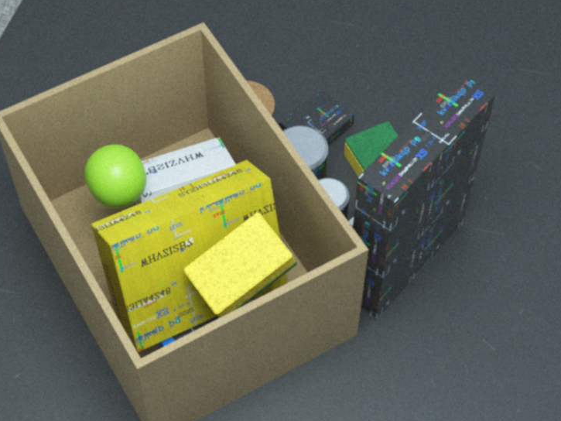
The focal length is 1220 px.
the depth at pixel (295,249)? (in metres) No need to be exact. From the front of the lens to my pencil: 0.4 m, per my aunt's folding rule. 1.6
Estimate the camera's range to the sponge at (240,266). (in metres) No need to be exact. 1.4
